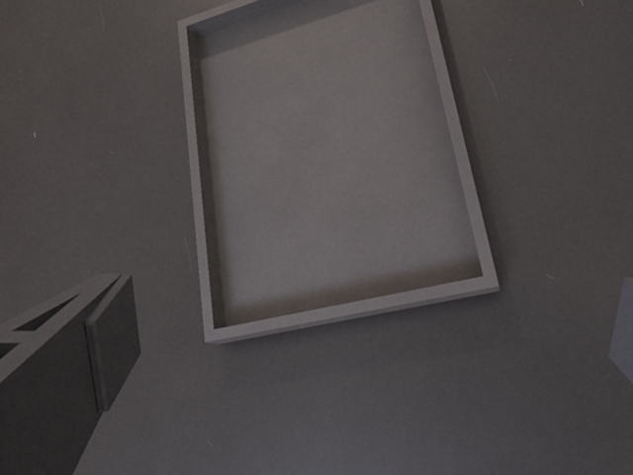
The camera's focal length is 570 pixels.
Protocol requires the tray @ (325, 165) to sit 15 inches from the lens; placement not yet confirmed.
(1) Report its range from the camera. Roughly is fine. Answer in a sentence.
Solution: Seen from the camera, the tray @ (325, 165) lies at a depth of 14 inches.
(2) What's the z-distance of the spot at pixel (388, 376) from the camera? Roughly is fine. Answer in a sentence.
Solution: Along the camera's viewing axis, the spot at pixel (388, 376) is 13 inches out.
